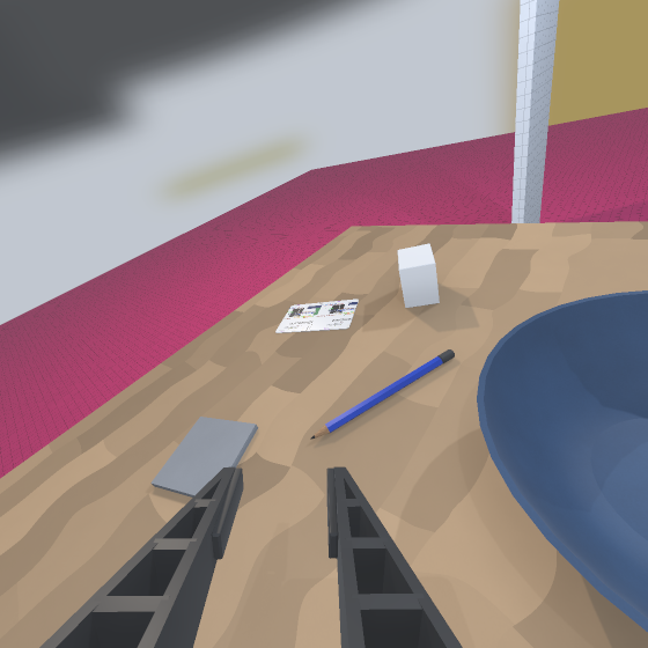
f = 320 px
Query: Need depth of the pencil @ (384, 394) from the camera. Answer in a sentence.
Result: The camera is 229 millimetres from the pencil @ (384, 394).
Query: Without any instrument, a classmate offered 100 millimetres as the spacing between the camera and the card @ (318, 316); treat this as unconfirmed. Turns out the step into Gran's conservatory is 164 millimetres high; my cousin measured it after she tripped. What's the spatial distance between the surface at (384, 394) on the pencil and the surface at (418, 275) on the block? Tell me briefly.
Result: 124 millimetres or so.
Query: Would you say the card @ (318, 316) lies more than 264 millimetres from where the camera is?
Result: Yes.
